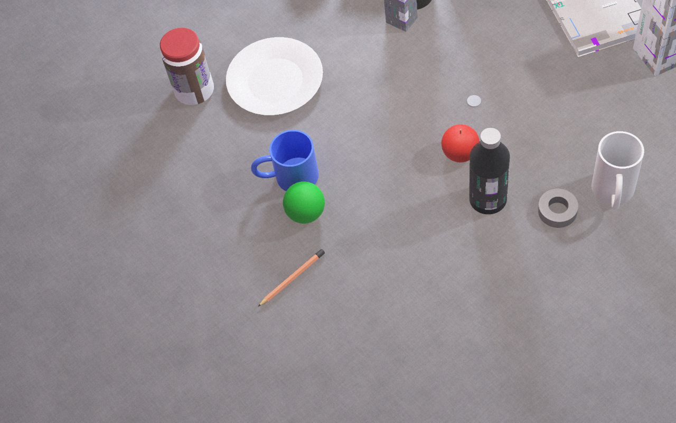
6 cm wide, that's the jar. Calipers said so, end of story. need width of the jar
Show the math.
True size = 6.0 cm (given)
So the width is 6.0 cm.
